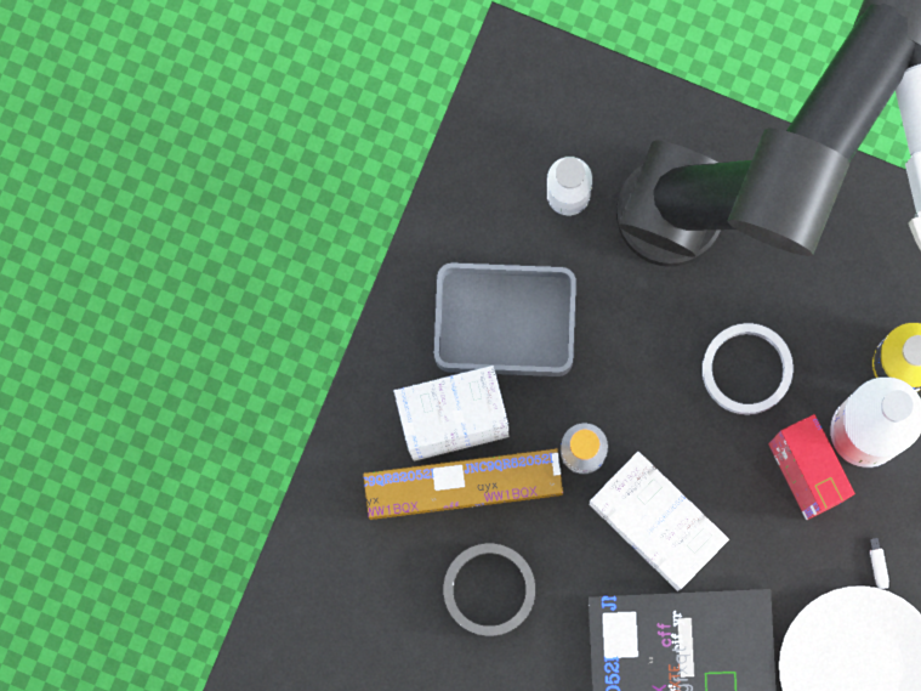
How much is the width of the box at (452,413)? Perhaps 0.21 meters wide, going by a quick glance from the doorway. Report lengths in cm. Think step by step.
Distance from the camera: about 337.9 cm
Edges: (402, 425), (501, 401)
Size in pixels = sqrt((501 - 402)^2 + (425 - 401)^2) = 102 px
Focal length: about 3390 px
Actual size = distance from the camera * size in pixels / focal length = 337.9 * 102 / 3390 = 10.2 cm
